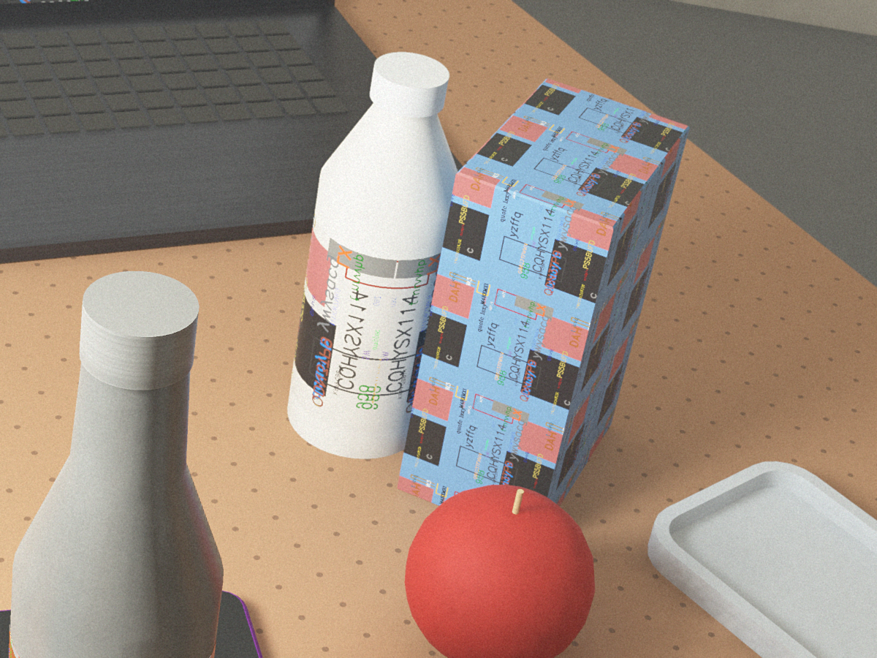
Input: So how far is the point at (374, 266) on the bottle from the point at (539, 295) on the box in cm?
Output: ~7.5 centimeters.
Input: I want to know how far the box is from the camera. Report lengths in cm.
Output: ~73.3 centimeters.
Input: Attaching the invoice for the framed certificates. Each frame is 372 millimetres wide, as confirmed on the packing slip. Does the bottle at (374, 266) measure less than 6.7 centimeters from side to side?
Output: Yes.
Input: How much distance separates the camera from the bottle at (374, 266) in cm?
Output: ~76.7 centimeters.
